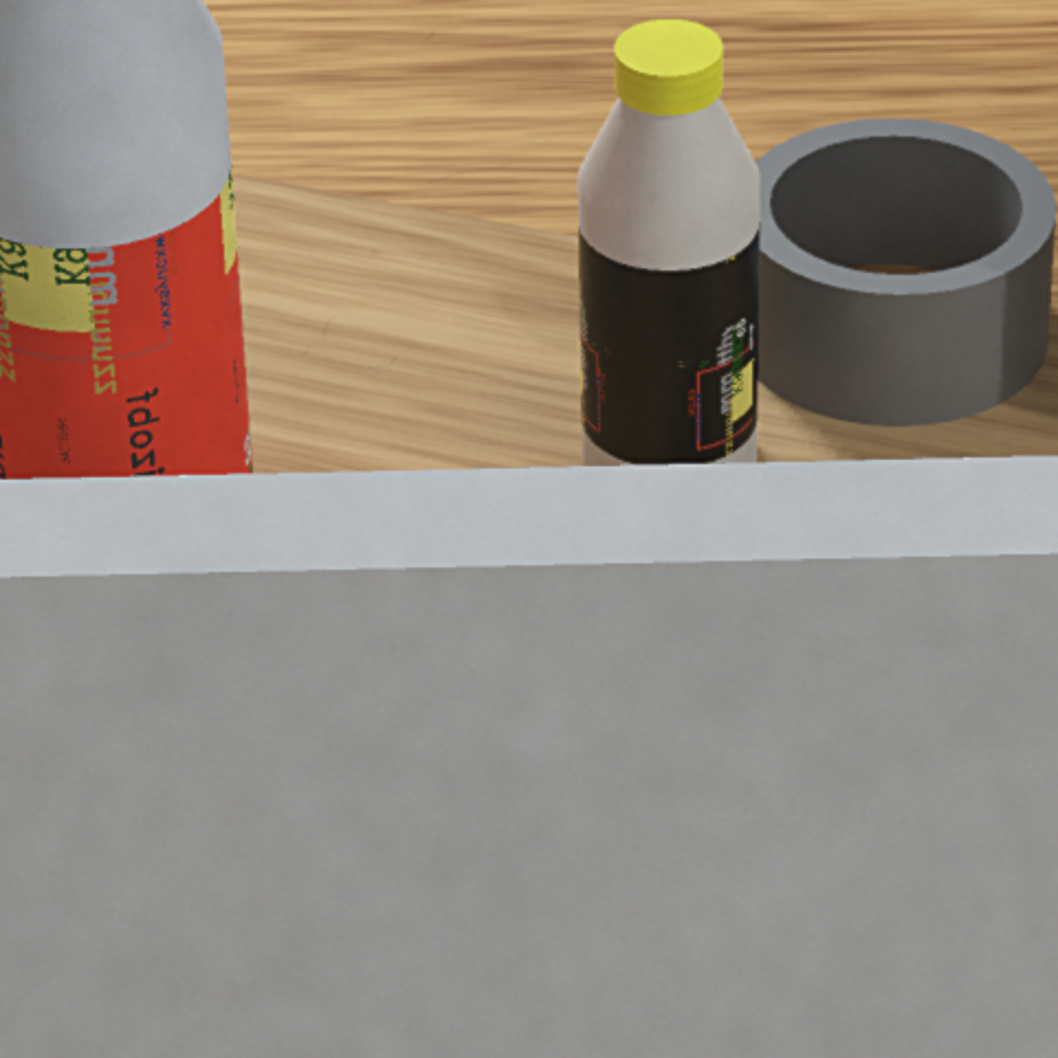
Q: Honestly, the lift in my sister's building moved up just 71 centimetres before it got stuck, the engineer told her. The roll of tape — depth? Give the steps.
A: Actual span ~ 8.8 cm
Edge pixels: (759, 272), (1052, 272)
Span in pixels = 1052 - 759 = 293 px
Focal length ~ 4450 px
Distance from the camera = focal length * actual span / span in pixels = 4450 * 8.8 / 293 = 133.7 cm
